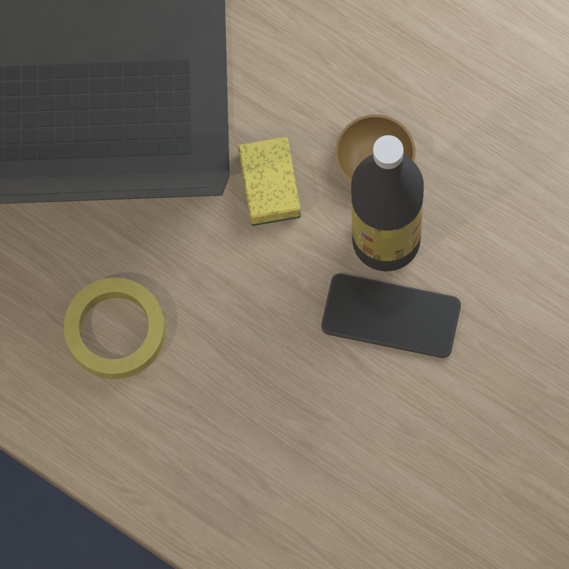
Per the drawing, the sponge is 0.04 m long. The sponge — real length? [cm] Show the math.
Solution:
Physical size = 4.0 cm (your figure)
Answer: 4.0 cm
